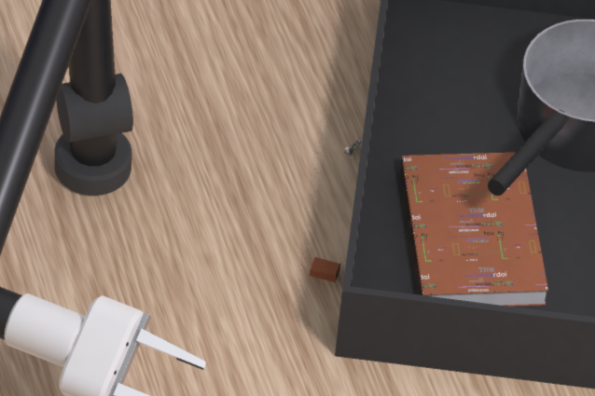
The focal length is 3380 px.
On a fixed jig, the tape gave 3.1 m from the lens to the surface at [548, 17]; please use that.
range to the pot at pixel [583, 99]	3.03 m
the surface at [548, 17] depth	3.1 m
